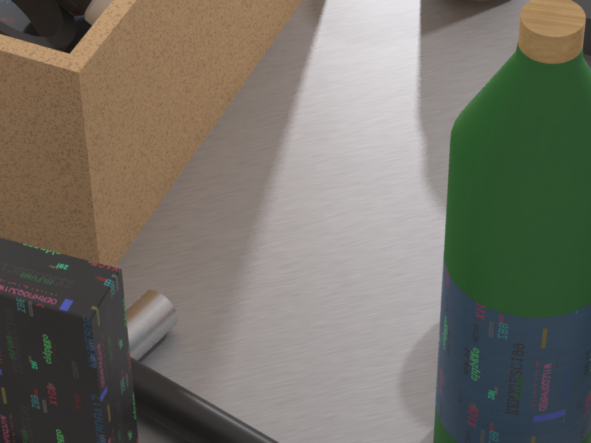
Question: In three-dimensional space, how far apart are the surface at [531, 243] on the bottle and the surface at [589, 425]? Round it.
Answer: approx. 7 inches

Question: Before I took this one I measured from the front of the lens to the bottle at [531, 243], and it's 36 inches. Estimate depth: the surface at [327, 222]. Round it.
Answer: approx. 47 inches

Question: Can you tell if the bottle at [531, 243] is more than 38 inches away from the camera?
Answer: no

